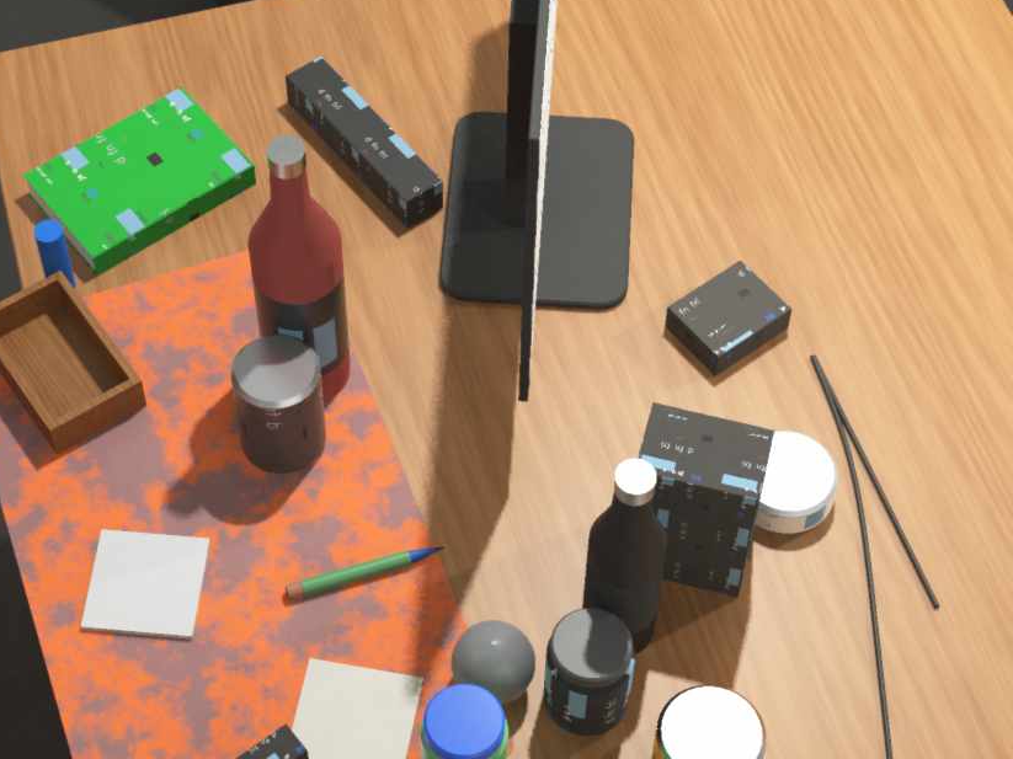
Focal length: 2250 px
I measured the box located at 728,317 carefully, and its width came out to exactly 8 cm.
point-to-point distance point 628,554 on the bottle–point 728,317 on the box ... 30 cm
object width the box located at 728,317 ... 8 cm
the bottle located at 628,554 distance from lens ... 146 cm
